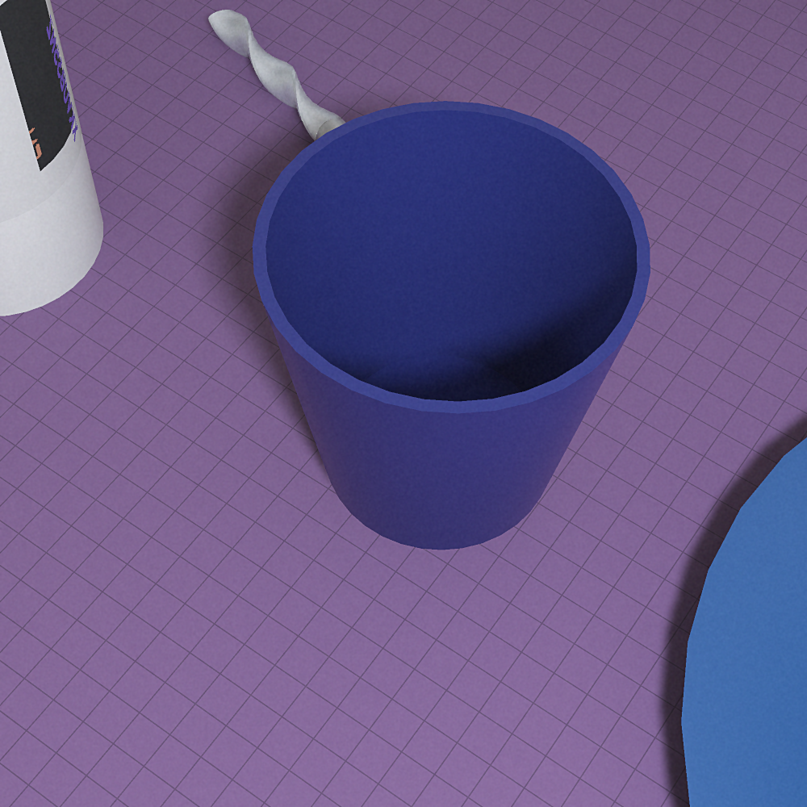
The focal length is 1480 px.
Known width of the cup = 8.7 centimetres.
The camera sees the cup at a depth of 40.9 centimetres.
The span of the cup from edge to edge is 8.7 centimetres.
